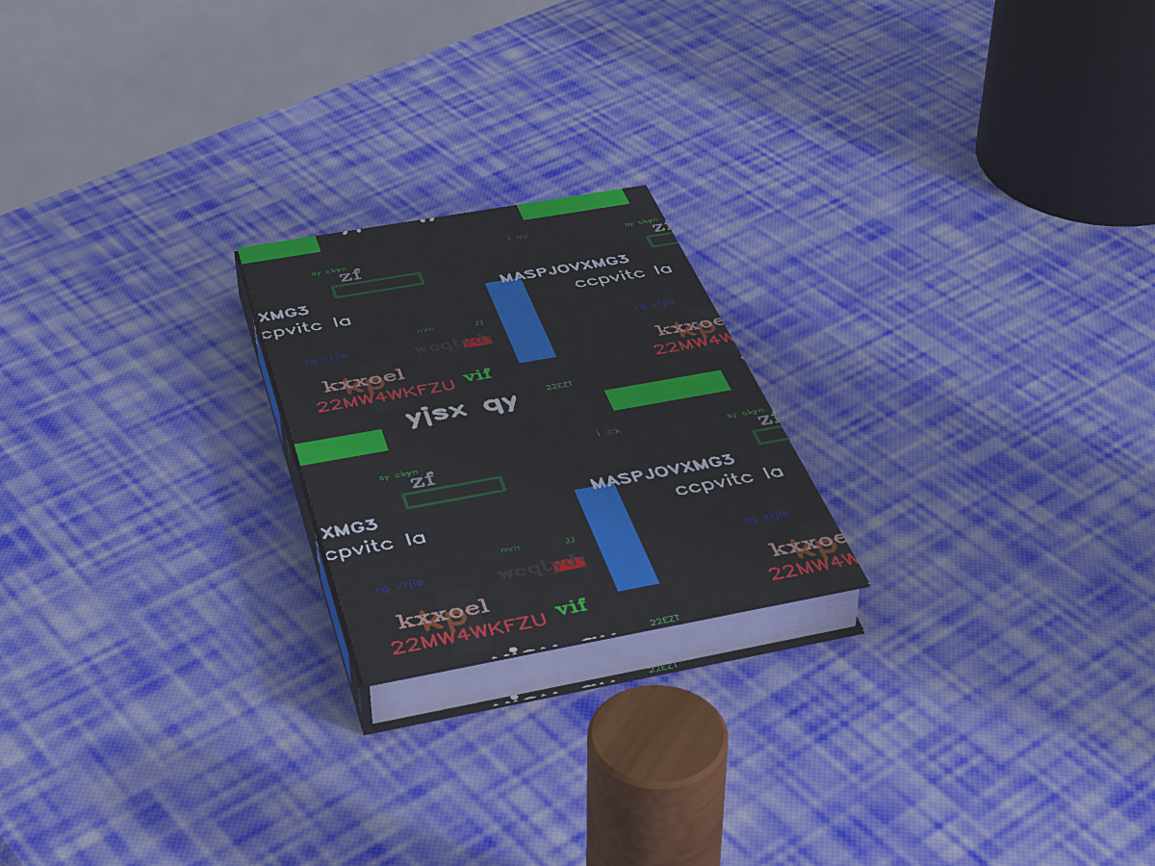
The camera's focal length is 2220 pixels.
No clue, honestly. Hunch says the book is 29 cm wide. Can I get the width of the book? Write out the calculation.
Distance from the camera ≈ 54.5 cm
Endpoints: (296, 492), (764, 397)
Apparent size = √((764 − 296)² + (492 − 397)²) = 478 px
True size = distance from the camera × apparent size / focal length = 54.5 × 478 / 2220 = 11.7 cm
